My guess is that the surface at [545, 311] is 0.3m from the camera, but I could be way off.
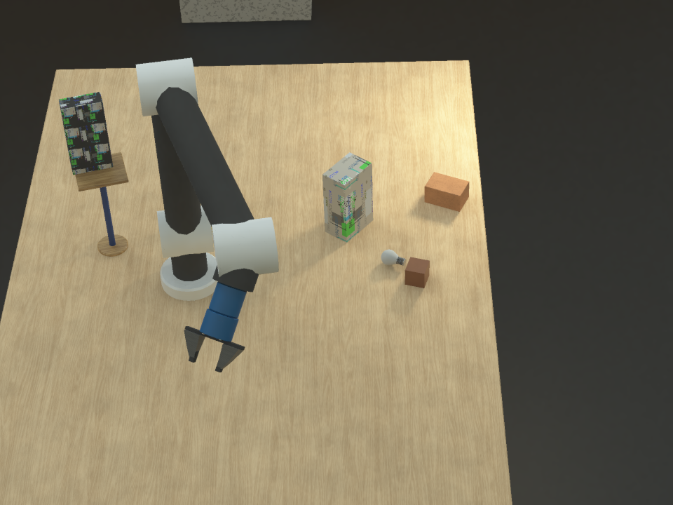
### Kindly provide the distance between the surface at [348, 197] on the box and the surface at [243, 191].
0.3m

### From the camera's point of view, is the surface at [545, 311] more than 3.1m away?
yes

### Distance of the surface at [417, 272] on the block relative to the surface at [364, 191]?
0.2m

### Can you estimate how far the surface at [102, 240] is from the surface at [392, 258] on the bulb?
0.7m

